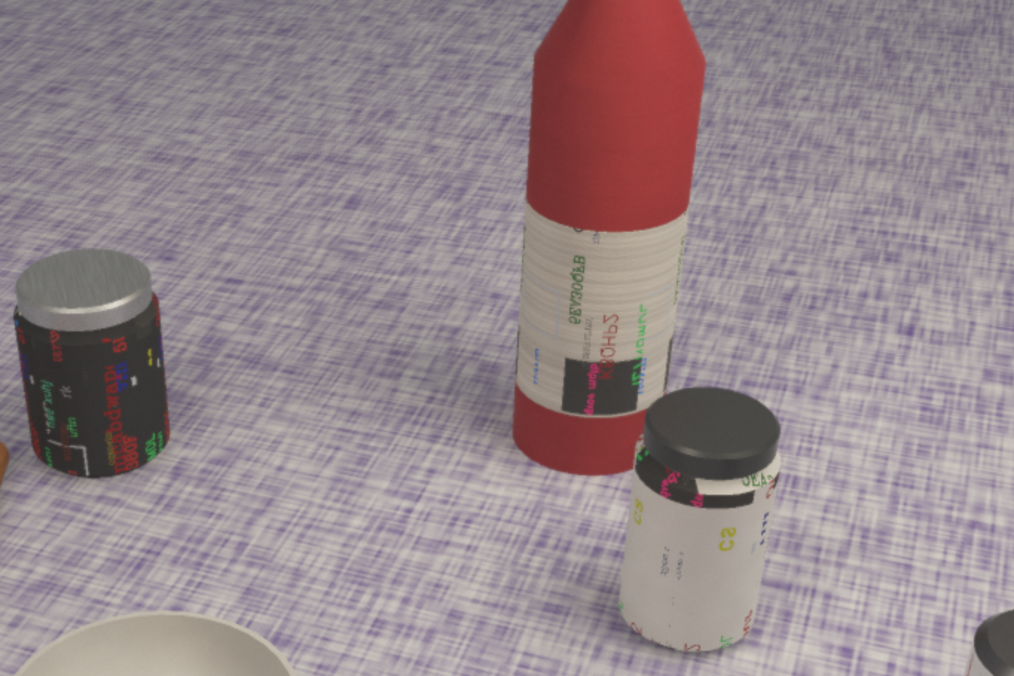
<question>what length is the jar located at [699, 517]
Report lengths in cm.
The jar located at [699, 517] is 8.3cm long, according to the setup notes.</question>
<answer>8.3cm</answer>
